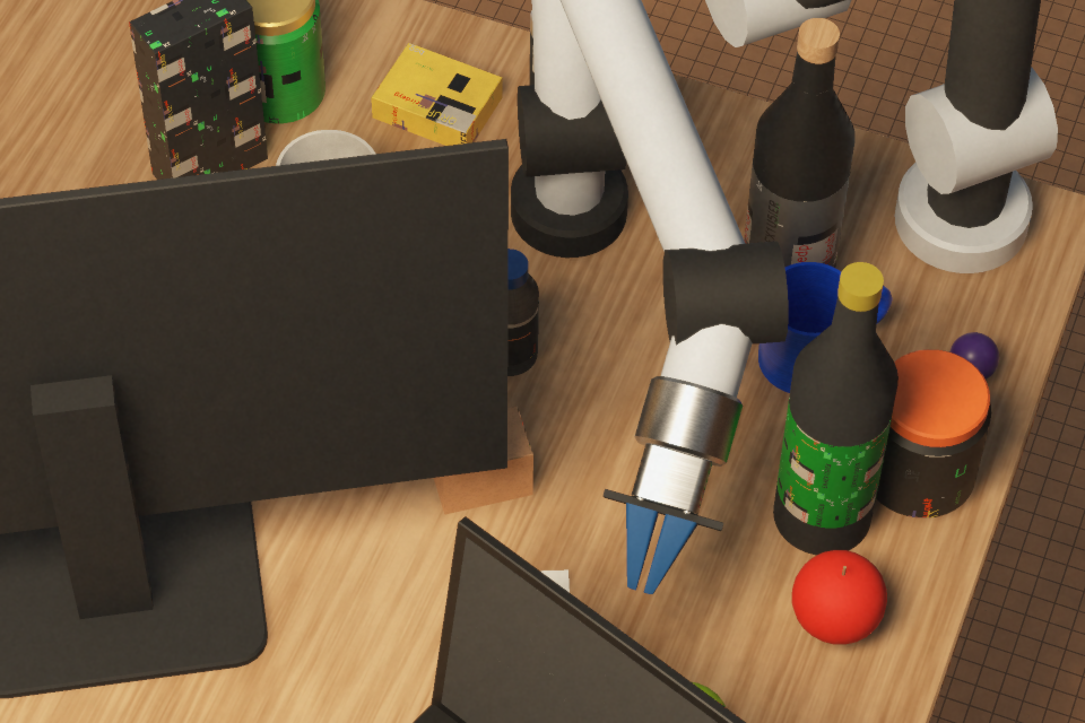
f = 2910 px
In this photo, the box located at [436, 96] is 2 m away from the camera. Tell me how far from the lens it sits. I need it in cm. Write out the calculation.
Depth ~ 200.0 cm (given)
No estimate is needed, so the answer is 200.0 cm.
